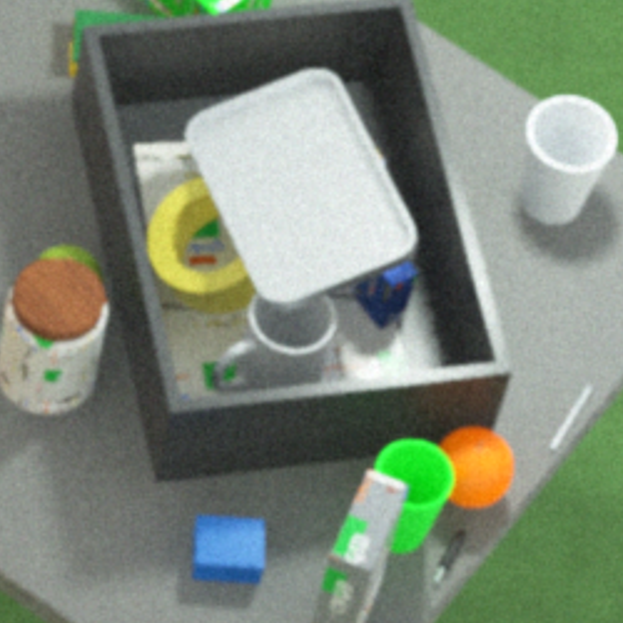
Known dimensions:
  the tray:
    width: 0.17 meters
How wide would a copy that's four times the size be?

That would be 0.68 meters.

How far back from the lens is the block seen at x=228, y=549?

4.63 meters from the camera.

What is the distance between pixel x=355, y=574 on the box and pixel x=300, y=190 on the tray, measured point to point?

0.49 meters

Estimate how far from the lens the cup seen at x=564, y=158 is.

The camera is 4.95 meters from the cup seen at x=564, y=158.

